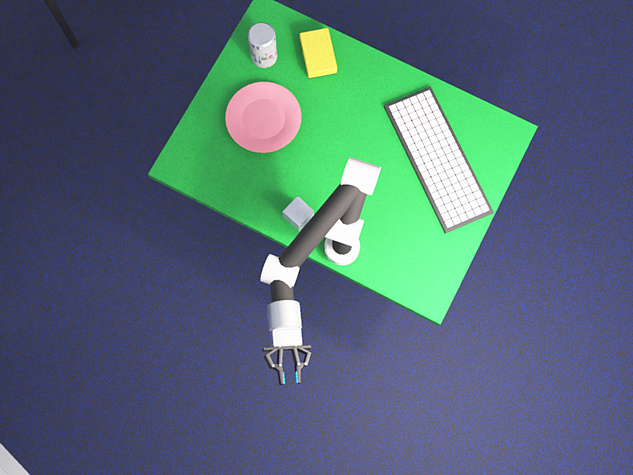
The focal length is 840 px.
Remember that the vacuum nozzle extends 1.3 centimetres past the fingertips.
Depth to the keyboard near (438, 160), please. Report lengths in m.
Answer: 2.07
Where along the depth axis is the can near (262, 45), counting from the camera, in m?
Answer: 2.03
